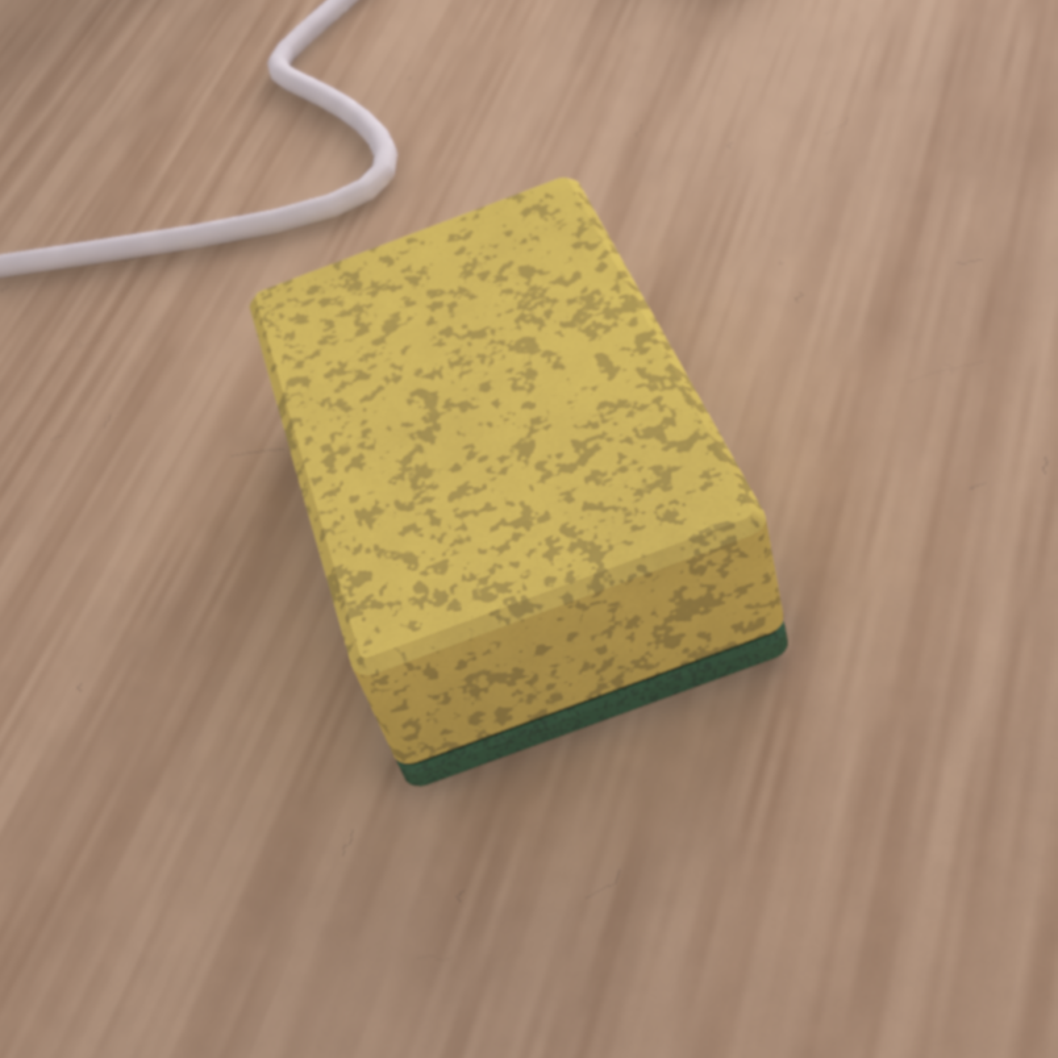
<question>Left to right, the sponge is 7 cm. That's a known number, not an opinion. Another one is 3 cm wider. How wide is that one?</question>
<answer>That comes to 10 cm.</answer>
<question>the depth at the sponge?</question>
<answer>It's 30.3 cm away.</answer>
